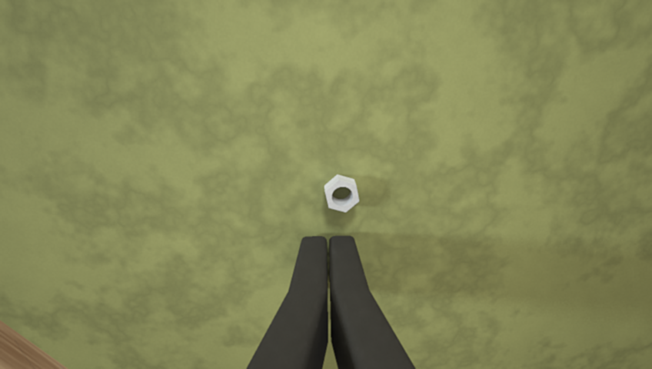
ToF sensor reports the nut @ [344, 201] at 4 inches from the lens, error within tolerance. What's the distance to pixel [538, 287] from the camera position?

4.8 inches.

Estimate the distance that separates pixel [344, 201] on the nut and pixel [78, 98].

3.2 inches.

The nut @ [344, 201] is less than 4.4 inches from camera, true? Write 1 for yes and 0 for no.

1

